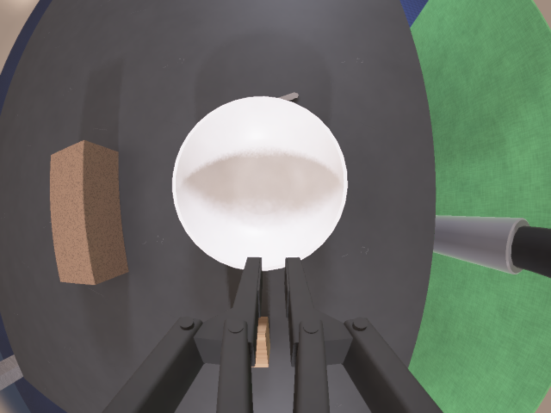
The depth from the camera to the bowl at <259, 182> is 24.5 centimetres.
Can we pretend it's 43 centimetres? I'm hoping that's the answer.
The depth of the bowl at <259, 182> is 24.5 centimetres.
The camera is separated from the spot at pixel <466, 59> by 39.3 centimetres.
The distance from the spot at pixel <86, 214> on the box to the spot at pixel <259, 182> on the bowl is 19.3 centimetres.
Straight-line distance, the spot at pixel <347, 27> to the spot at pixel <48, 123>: 52.3 centimetres.
